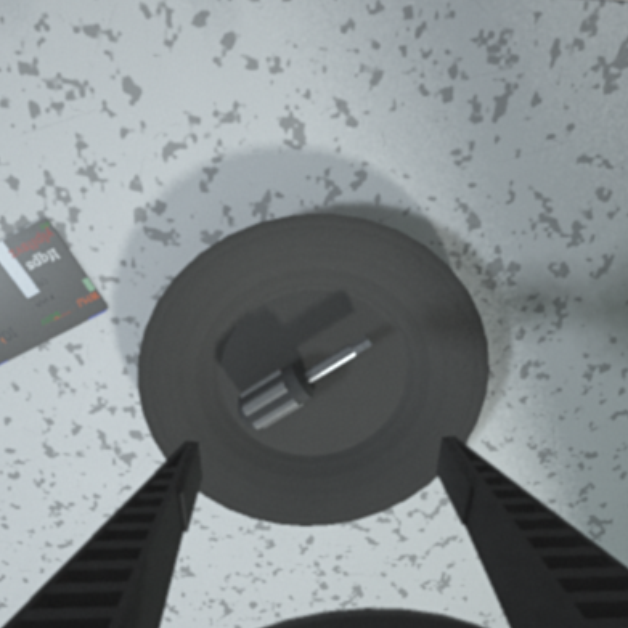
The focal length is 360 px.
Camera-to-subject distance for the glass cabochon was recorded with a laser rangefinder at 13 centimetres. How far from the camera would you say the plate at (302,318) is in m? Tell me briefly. Estimated at 0.193 m.
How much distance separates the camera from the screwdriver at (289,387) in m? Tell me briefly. Somewhere near 0.183 m.
